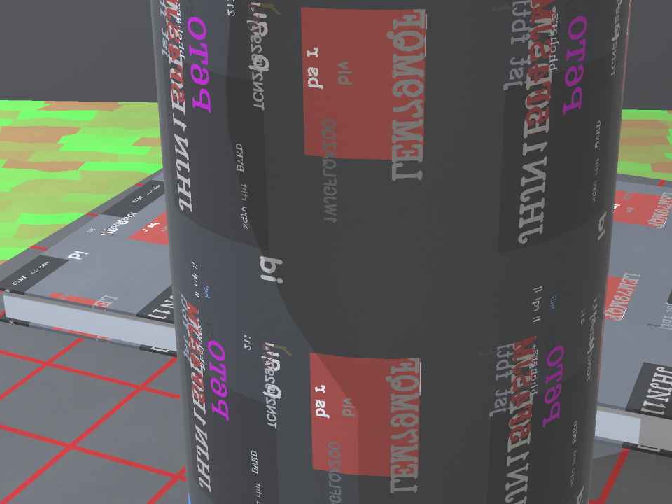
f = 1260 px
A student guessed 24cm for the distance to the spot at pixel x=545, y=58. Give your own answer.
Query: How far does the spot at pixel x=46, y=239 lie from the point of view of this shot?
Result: 43.9cm
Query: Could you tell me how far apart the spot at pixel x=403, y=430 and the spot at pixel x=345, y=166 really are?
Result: 4.4cm
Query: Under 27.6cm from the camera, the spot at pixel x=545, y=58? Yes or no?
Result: yes
